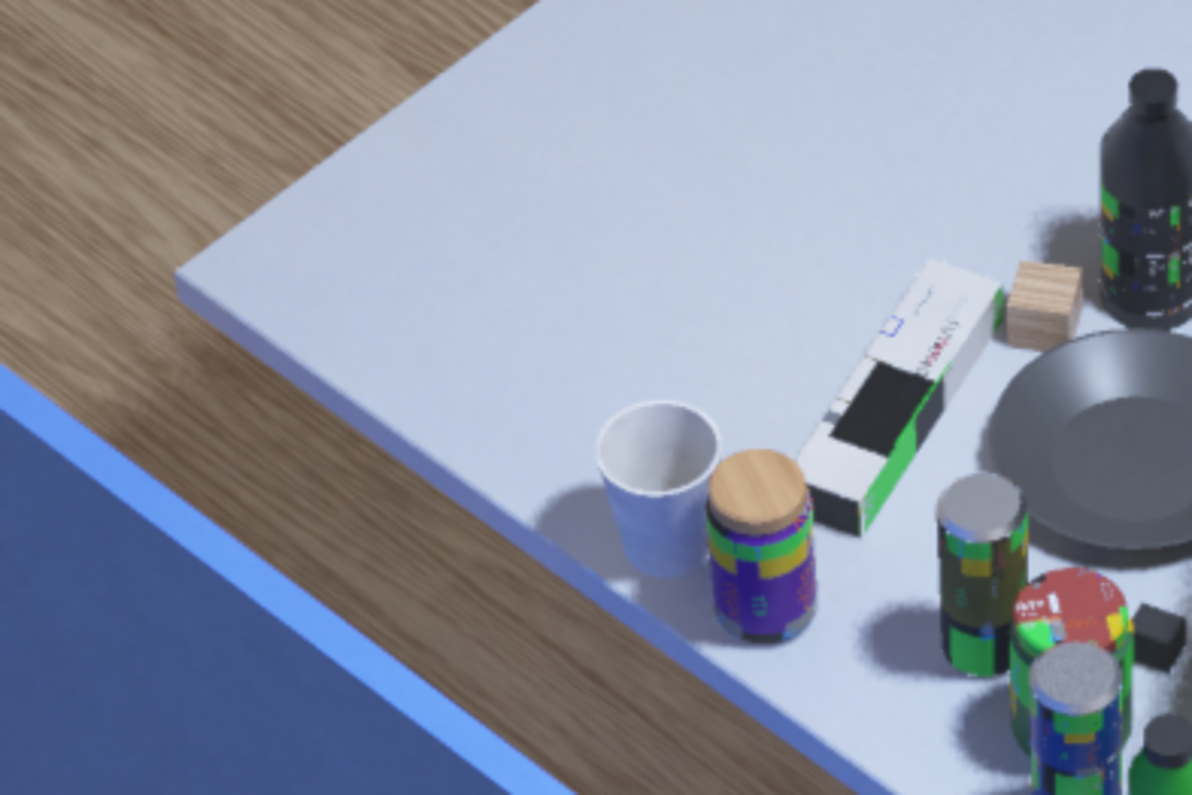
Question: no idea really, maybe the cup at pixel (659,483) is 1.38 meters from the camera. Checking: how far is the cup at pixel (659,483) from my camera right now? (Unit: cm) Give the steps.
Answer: True size ≈ 5.8 cm
Edge pixels: (608, 490), (705, 490)
Size in pixels = 705 - 608 = 97 px
Focal length ≈ 5530 px
Depth = focal length · true size / size in pixels = 5530 · 5.8 / 97 = 330.7 cm
